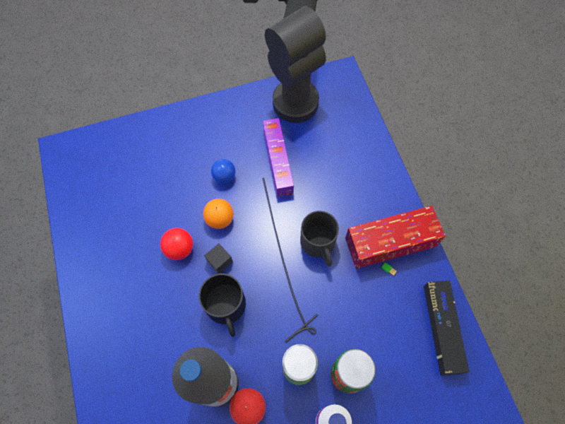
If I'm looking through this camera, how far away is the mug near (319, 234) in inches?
Around 44.8 inches.
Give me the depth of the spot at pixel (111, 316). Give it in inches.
Depth: 42.2 inches.
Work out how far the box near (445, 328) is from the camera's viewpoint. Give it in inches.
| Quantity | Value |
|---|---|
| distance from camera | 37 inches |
37 inches, going by the figure you gave.
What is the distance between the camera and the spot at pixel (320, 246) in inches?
Depth: 38.2 inches.
